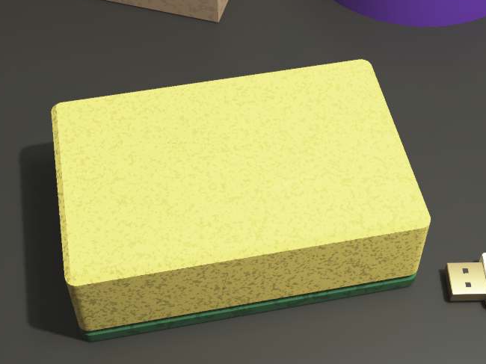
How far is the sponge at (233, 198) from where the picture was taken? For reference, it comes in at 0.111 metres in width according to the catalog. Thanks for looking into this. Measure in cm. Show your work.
Real span = 11.1 cm (from the question)
Edge pixels: (60, 224), (409, 164)
Span in pixels = √((409 - 60)² + (224 - 164)²) = 354 px
Focal length ≈ 930 px
Distance from the camera = focal length · real span / span in pixels = 930 · 11.1 / 354 = 29.2 cm
